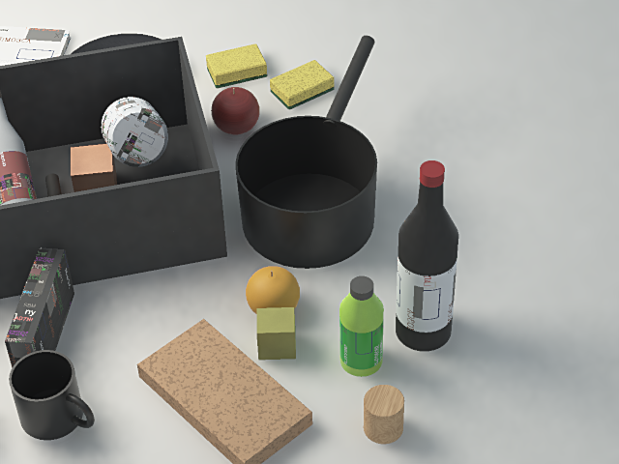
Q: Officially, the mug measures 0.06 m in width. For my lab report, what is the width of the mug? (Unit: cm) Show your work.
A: Actual size = 6.0 cm, as given
So the width is 6.0 cm.
